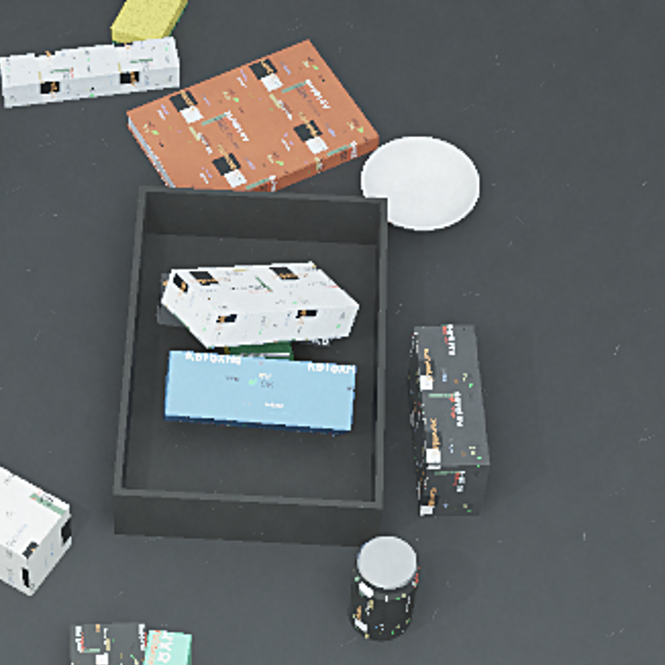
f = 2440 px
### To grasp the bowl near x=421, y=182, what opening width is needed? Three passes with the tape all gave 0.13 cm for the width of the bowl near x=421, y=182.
About 0.13 meters, going by the photo. Is 0.13 cm a typo?

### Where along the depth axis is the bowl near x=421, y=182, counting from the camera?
2.65 meters

